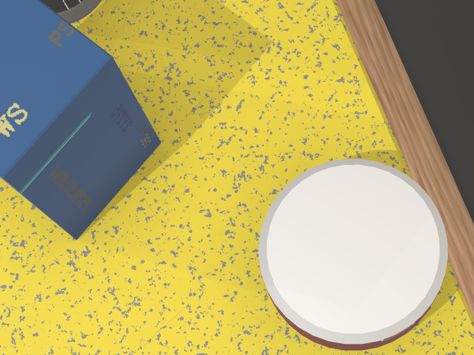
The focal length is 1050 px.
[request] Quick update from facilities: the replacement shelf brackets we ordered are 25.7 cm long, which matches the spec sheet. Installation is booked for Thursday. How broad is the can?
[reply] 8.4 cm
